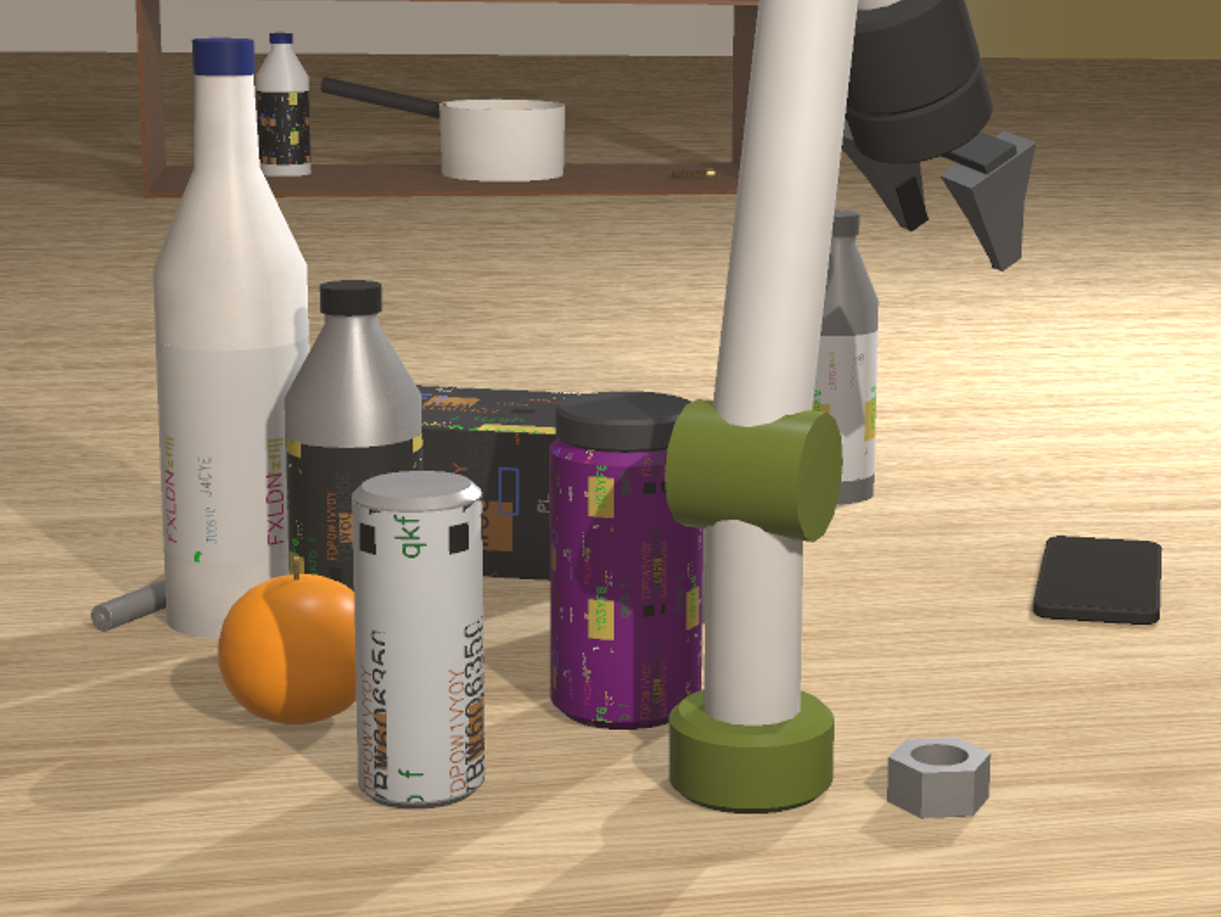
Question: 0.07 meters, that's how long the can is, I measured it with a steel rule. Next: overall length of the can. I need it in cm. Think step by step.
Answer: Actual size = 7.0 cm (given)
No estimate is needed, so the answer is 7.0 cm.
